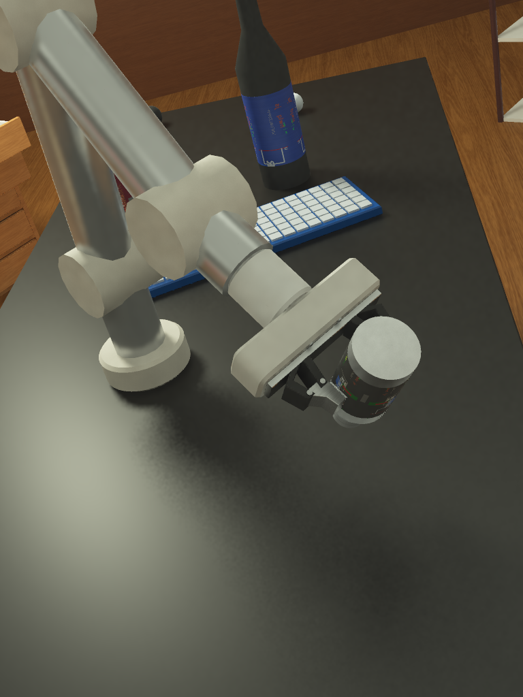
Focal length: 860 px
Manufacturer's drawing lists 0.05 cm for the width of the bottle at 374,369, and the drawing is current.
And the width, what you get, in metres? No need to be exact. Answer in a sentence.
That 0.05 cm doesn't fit this picture. I'd estimate 0.05 m.
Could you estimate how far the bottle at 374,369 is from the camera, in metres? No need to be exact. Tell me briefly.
Somewhere near 0.63 m.
